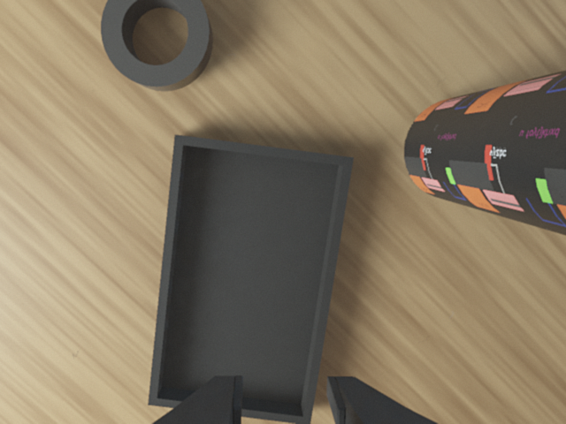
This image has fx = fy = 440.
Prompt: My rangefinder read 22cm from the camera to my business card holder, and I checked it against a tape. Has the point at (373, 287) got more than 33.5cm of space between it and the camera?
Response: no

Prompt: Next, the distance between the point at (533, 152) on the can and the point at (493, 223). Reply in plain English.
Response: It comes to 13.3cm.

